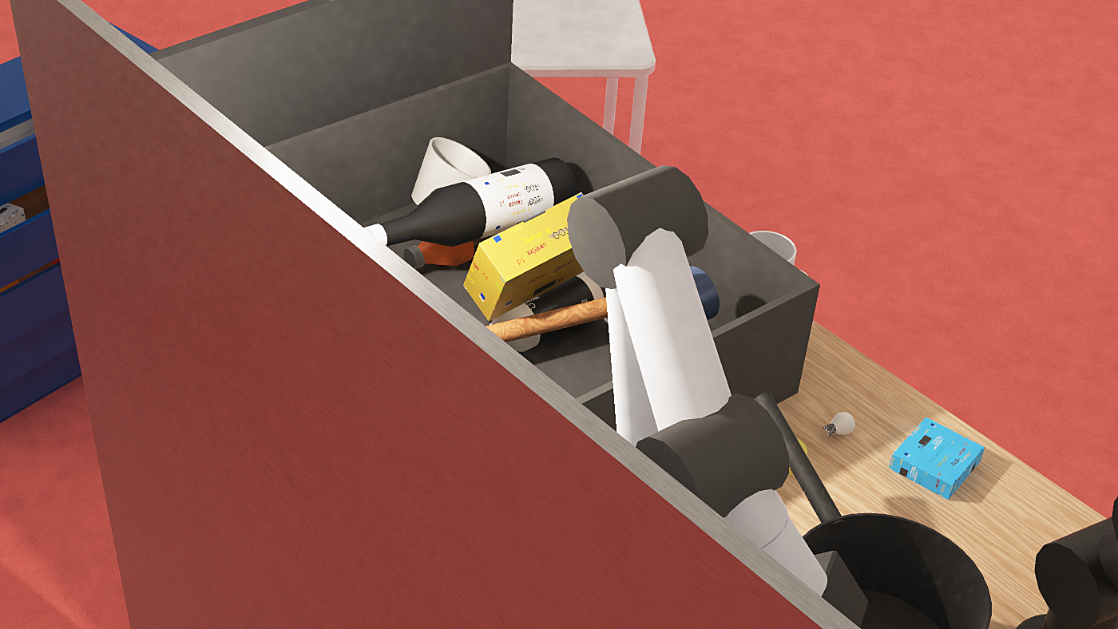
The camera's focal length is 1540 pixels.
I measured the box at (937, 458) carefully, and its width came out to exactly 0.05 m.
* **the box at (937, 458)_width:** 0.05 m.
